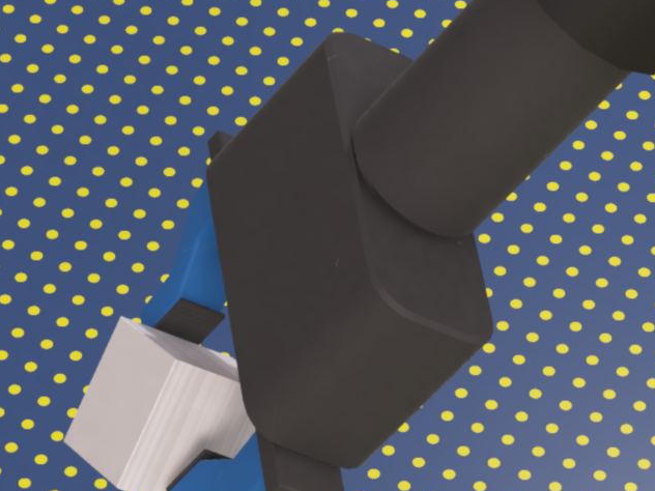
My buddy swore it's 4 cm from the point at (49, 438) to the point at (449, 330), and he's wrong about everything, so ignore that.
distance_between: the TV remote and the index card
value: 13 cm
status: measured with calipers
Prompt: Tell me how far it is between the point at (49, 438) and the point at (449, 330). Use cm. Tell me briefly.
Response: ~44 cm

